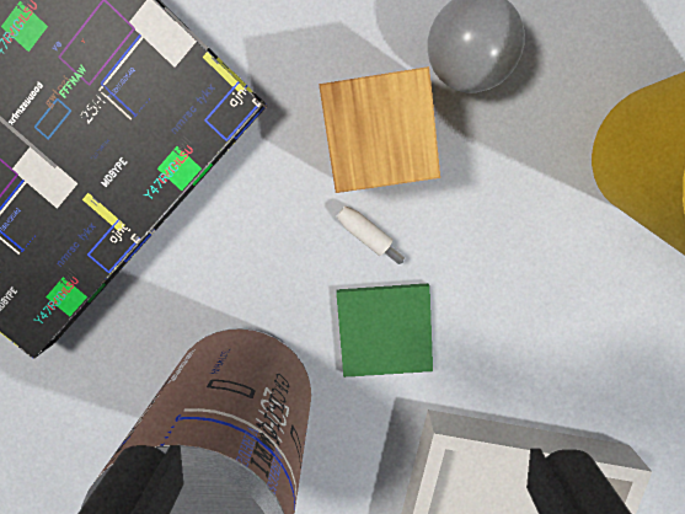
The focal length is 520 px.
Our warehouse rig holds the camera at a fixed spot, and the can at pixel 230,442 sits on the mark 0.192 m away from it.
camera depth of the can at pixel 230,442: 0.192 m.
